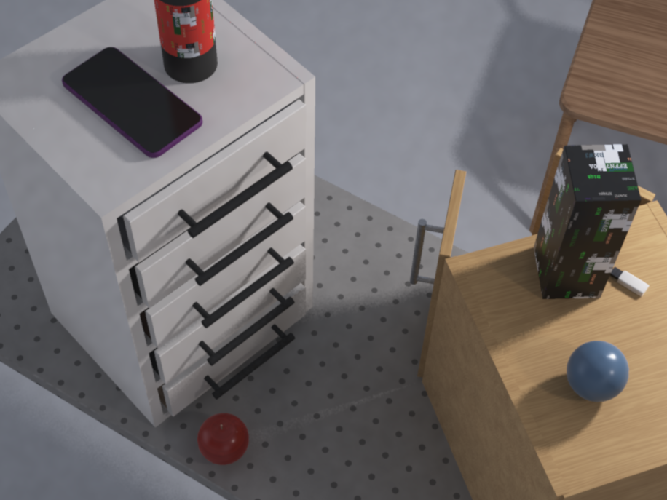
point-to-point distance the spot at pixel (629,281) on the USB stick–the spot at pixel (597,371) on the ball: 6.8 in.
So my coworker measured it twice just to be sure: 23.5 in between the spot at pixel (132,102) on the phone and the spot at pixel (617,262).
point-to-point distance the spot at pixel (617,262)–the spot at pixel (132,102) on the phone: 23.5 in.
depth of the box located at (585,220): 46.2 in.
